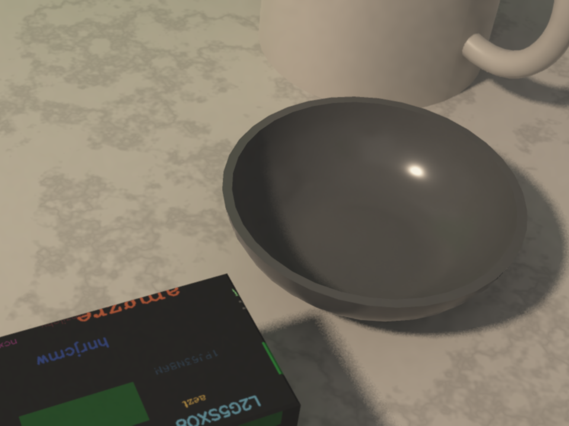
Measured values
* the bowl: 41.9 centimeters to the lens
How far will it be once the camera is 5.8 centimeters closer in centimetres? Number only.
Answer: 36.1
